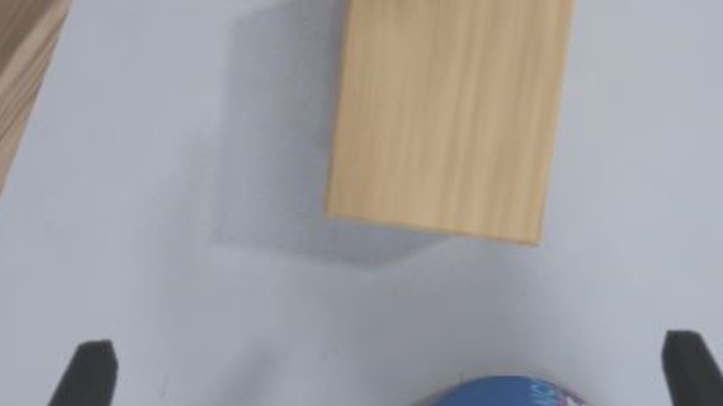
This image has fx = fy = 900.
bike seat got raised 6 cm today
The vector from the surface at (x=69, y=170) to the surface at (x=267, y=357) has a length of 8 cm.
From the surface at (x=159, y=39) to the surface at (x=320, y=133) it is 6 cm.
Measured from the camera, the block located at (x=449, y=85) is 19 cm away.
